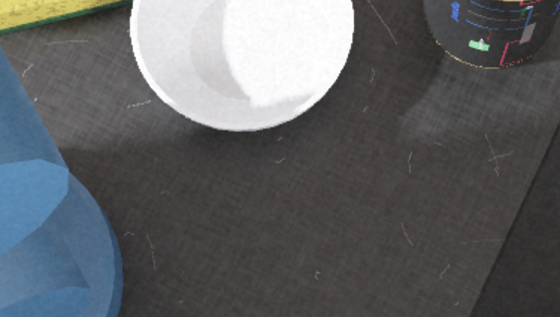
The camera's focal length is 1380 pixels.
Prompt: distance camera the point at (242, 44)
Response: About 75.7 centimeters.

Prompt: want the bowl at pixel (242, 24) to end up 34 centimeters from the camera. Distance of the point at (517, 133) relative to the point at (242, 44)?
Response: Roughly 15.7 centimeters.

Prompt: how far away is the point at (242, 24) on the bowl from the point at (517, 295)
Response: The distance is about 64.9 centimeters.

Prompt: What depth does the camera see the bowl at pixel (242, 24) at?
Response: 76 centimeters from the camera.

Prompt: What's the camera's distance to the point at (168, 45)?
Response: 74.9 centimeters, roughly.

